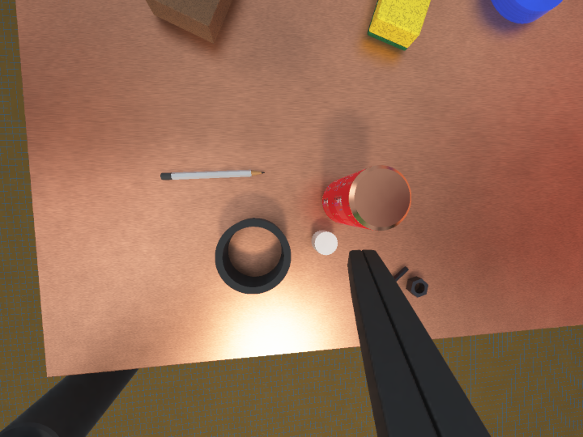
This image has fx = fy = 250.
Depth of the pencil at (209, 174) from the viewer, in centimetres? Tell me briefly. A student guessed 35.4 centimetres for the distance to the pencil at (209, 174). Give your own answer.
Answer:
It's 33.4 centimetres away.
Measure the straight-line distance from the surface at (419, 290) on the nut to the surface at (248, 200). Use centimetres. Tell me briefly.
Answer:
approx 29.2 centimetres
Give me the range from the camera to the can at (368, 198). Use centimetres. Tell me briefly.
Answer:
Roughly 24.2 centimetres from the viewpoint.
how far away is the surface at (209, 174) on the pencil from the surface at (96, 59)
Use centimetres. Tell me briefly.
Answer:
Somewhere around 20.6 centimetres.
